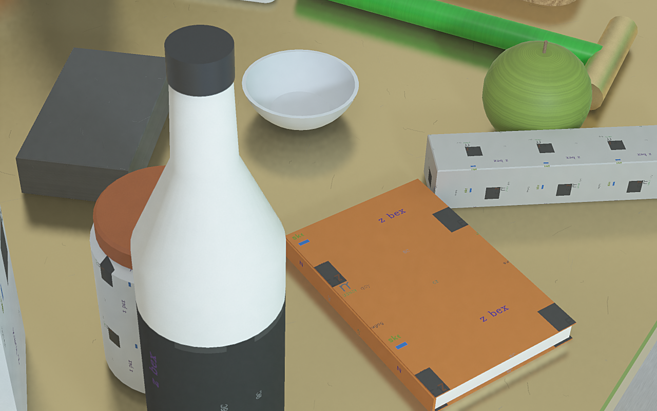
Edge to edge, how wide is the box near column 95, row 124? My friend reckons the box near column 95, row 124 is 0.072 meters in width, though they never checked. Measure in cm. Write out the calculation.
Distance ~ 93.7 cm
Edge pixels: (36, 118), (160, 132)
Span in pixels = sqrt((160 - 36)**2 + (132 - 118)**2) = 125 px
Focal length ~ 1240 px
Real span = distance * span in pixels / focal length = 93.7 * 125 / 1240 = 9.4 cm
